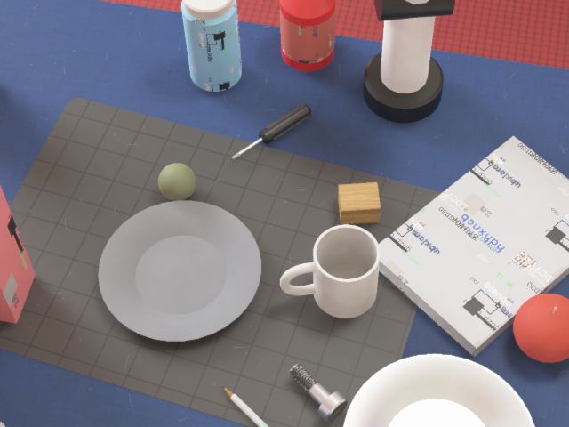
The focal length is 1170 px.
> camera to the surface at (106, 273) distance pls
About 1.26 metres.
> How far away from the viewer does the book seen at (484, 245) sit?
About 1.26 metres.
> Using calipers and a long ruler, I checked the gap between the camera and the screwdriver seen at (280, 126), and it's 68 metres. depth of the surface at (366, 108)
About 1.4 metres.
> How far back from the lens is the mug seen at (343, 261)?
About 1.27 metres.
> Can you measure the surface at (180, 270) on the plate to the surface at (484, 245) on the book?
About 0.33 metres.
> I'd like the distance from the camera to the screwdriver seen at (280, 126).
68 metres can't be right. It looks like about 1.36 metres.
